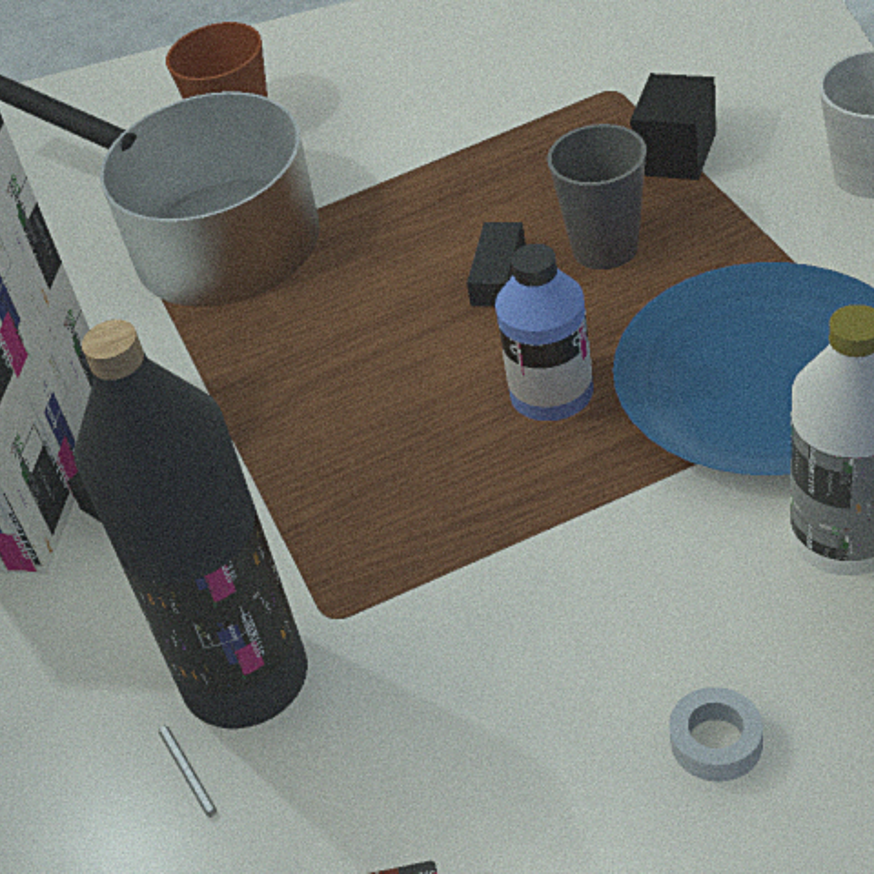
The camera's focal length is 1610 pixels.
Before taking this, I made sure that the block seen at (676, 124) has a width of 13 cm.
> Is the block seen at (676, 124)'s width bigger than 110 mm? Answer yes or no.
Yes
